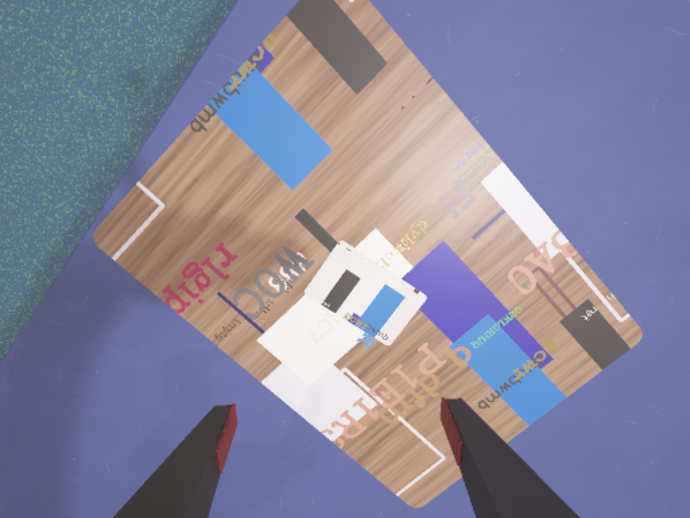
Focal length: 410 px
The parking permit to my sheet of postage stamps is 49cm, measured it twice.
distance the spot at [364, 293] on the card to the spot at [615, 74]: 24cm
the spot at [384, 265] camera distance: 32.5cm
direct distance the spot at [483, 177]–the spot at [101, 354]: 33.7cm
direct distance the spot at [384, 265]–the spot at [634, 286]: 20.7cm
